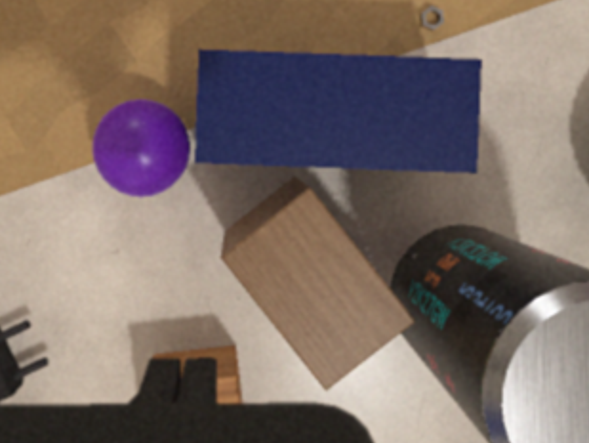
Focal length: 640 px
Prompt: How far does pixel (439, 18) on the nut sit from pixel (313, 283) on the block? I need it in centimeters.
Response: Between pixel (313, 283) on the block and pixel (439, 18) on the nut, the distance is 14 cm.

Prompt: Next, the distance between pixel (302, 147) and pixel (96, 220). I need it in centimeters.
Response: From pixel (302, 147) to pixel (96, 220) it is 12 cm.

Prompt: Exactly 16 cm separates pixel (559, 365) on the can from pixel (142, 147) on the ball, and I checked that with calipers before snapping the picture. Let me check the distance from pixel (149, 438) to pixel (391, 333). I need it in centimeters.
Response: A string stretched from pixel (149, 438) to pixel (391, 333) would measure 18 cm.

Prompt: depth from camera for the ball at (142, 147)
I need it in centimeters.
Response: The camera is separated from the ball at (142, 147) by 25 cm.

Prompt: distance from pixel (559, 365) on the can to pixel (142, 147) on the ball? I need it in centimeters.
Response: A string stretched from pixel (559, 365) on the can to pixel (142, 147) on the ball would measure 16 cm.

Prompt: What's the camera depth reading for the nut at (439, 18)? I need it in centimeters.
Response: Seen from the camera, the nut at (439, 18) lies at a depth of 29 cm.

